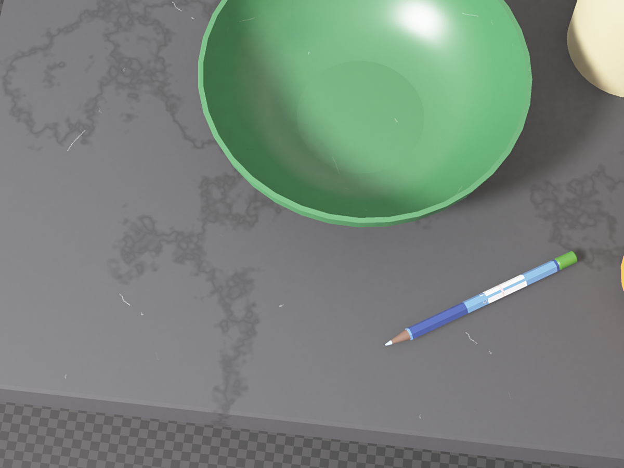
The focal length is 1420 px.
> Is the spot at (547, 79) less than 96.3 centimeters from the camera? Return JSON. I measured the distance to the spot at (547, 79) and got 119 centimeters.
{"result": false}
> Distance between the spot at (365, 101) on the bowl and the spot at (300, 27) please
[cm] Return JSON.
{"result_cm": 8.3}
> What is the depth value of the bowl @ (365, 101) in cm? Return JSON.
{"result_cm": 117.3}
